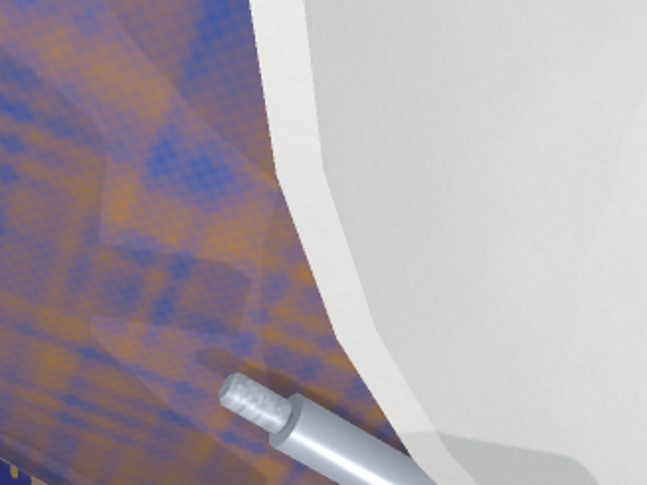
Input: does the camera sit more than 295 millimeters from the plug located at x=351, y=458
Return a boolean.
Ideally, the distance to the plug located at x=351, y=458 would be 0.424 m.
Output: False.
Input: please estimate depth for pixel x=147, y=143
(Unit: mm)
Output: 105 millimeters.
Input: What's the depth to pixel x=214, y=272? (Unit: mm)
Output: 118 millimeters.
